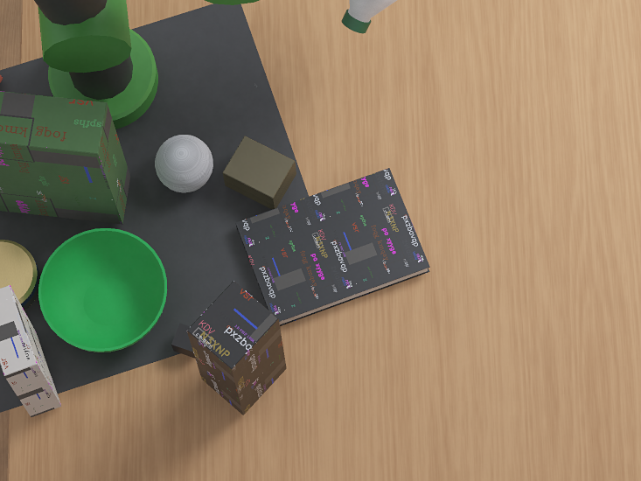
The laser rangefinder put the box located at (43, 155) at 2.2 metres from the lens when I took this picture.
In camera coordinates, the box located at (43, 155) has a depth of 2.2 metres.
